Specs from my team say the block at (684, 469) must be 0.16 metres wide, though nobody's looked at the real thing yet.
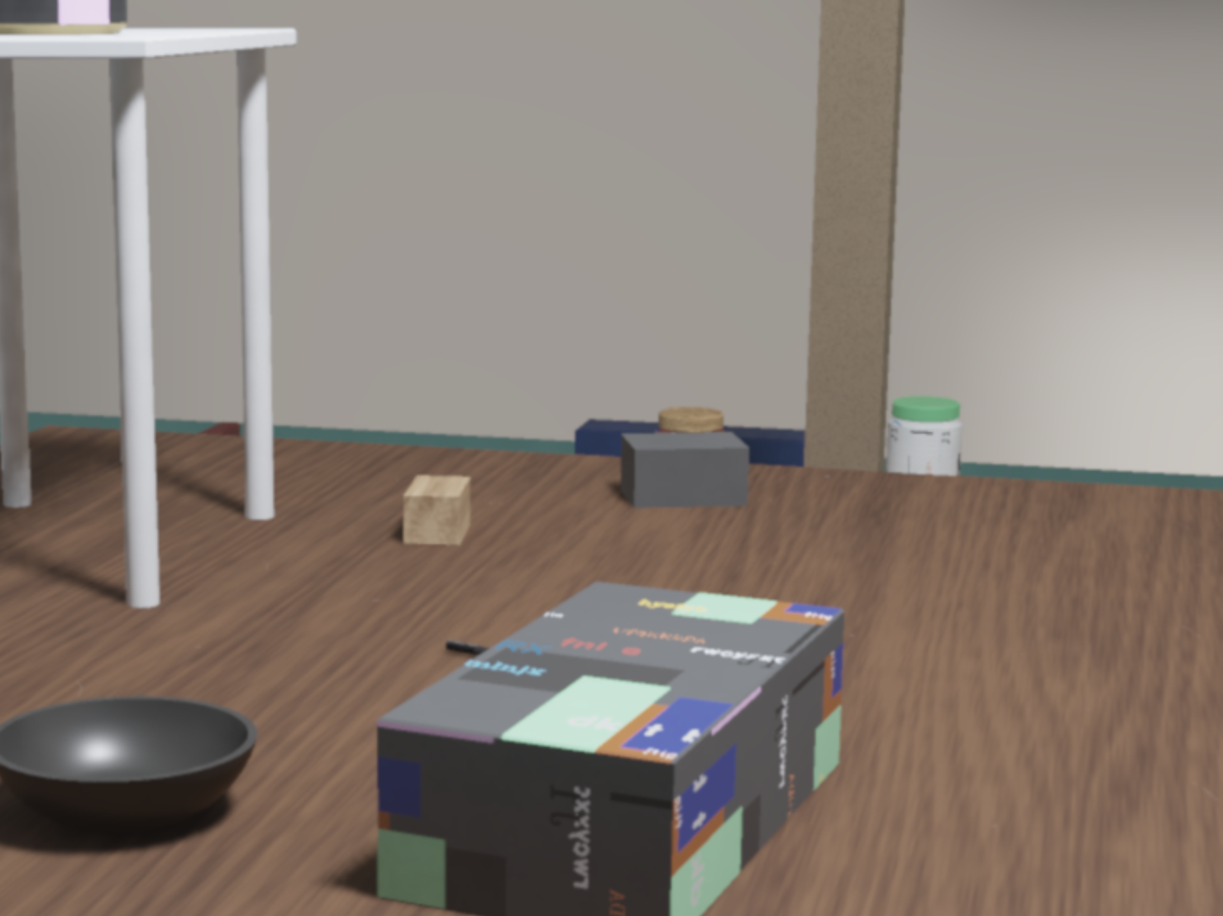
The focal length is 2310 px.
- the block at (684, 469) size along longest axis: 0.064 metres.
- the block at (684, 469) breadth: 0.04 metres.
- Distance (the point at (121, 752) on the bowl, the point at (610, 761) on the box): 0.209 metres.
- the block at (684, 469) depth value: 1.184 metres.
